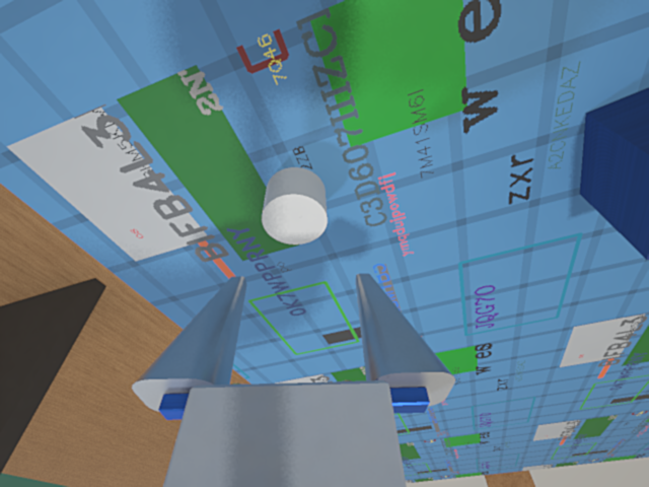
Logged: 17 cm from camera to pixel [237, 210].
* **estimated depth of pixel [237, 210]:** 17 cm
